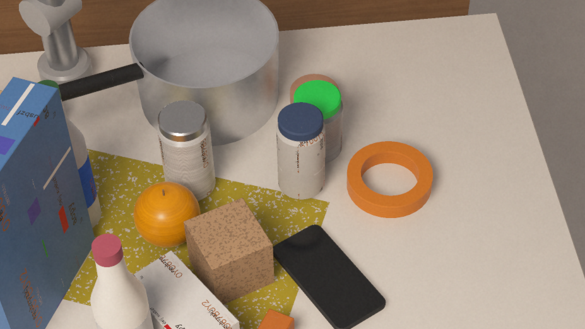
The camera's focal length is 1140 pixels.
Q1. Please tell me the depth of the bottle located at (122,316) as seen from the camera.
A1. 4 feet.

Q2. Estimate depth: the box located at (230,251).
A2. 4.4 feet.

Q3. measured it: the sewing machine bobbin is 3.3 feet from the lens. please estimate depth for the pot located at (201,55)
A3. 5.5 feet.

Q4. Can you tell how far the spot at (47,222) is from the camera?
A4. 4.2 feet.

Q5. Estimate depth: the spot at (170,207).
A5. 4.6 feet.

